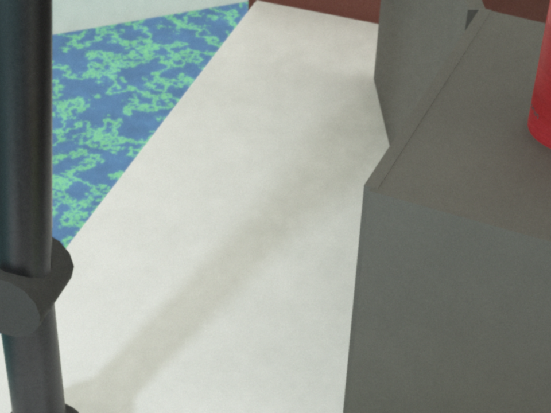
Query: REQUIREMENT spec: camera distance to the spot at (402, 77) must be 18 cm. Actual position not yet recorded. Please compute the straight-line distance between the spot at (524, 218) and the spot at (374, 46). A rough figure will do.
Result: Approximately 80 cm
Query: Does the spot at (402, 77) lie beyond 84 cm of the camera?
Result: Yes
